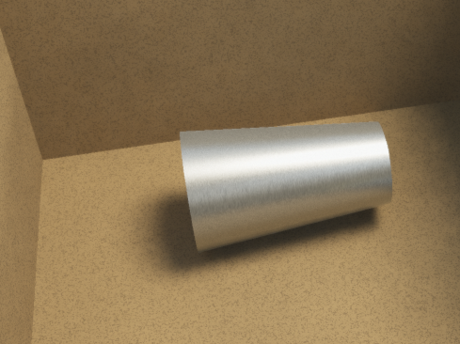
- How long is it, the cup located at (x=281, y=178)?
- Maybe 11 cm.
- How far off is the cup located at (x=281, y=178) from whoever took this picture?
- Its depth is about 49 cm.
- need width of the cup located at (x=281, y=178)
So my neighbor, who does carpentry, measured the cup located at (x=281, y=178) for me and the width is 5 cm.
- 5 cm
